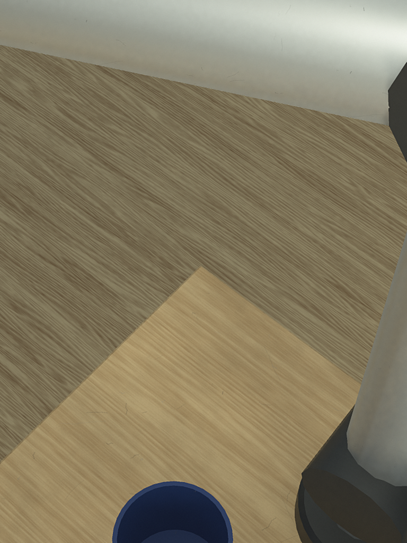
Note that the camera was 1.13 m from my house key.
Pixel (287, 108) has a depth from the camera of 2.129 m.
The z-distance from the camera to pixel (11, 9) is 0.408 m.
